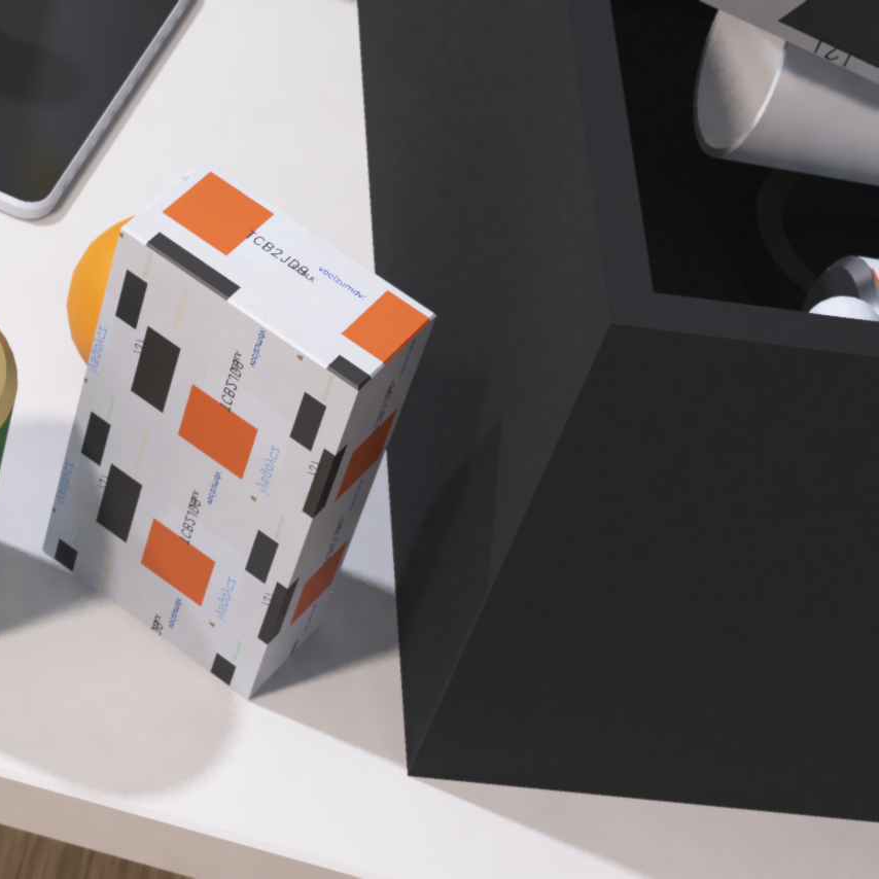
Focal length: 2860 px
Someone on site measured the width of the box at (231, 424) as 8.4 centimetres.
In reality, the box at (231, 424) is 8.4 centimetres wide.
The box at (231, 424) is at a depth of 75.9 centimetres.
